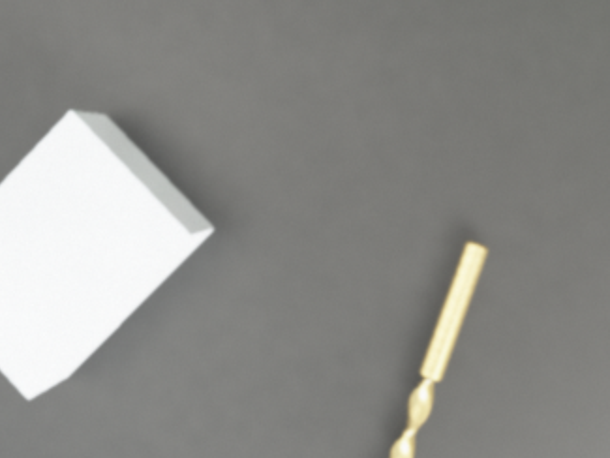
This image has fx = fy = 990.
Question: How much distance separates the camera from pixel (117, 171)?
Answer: 21.2 cm

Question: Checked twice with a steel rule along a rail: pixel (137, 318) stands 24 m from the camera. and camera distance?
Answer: I think there's been a mix-up: it looks like 23.8 cm, not 24 m.

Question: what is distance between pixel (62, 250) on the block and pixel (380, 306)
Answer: 7.3 cm

